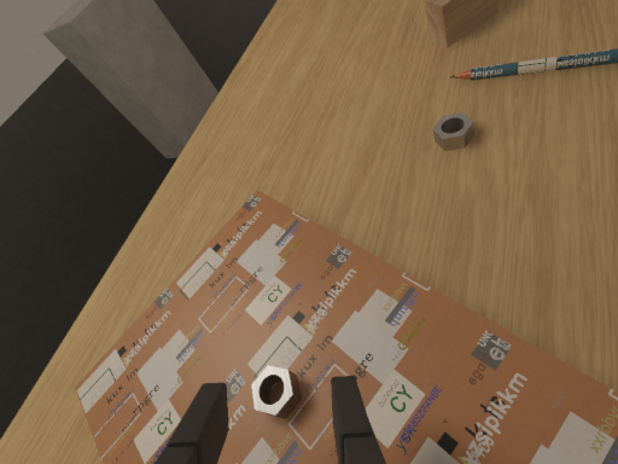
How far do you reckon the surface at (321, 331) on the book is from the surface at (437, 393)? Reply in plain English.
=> Around 49 mm, point to point.
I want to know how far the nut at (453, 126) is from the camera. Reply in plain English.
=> Depth: 221 mm.
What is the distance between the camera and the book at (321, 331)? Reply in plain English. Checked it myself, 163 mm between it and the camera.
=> Using the given value, 163 mm.
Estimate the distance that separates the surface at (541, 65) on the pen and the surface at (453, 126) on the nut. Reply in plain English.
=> I get 66 mm.
